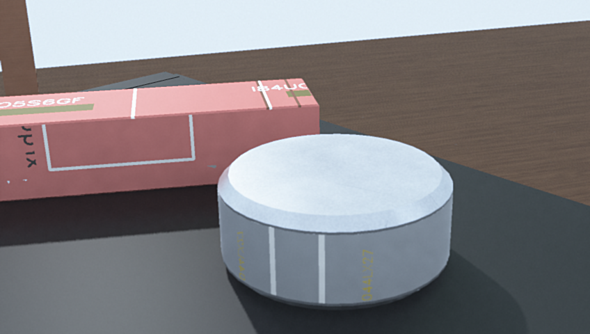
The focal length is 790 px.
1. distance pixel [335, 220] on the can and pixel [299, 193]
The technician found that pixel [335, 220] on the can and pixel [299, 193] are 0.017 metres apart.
0.017 metres
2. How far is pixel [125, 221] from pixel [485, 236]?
0.114 metres
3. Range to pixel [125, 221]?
0.258 metres
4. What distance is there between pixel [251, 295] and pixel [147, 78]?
0.227 metres
